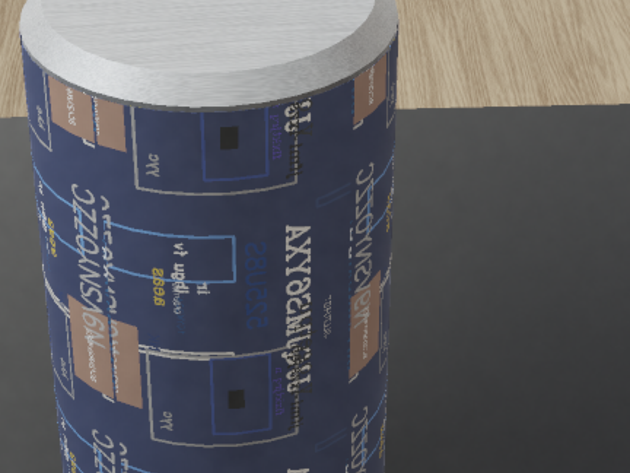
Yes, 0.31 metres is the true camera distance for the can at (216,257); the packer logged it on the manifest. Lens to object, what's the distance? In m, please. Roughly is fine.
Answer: 0.31 metres.
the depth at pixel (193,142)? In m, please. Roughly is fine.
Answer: 0.3 metres.
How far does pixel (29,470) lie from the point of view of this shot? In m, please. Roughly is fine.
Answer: 0.4 metres.
